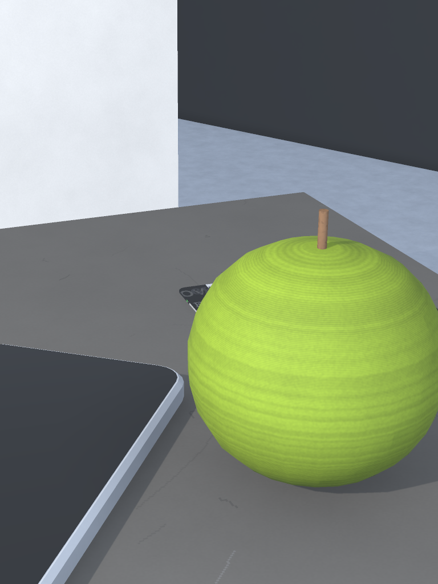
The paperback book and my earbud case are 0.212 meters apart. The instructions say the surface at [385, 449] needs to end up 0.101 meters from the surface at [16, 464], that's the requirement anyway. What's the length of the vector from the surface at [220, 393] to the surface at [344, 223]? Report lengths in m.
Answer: 0.238 meters
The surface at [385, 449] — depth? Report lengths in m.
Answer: 0.261 meters
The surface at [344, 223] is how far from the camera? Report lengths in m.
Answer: 0.486 meters
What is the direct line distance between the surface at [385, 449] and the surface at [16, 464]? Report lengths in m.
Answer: 0.097 meters
